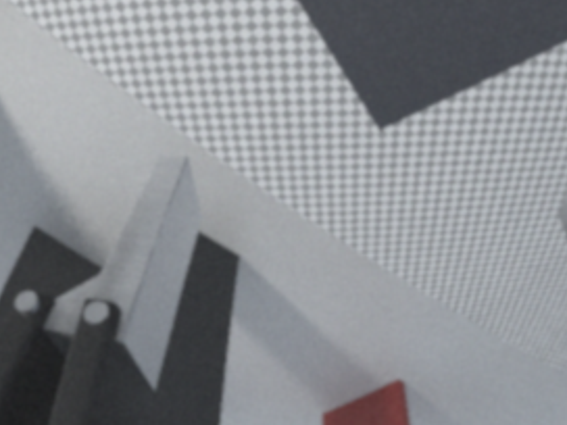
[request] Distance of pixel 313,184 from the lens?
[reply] ~512 mm
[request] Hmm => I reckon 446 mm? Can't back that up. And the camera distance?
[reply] ~512 mm
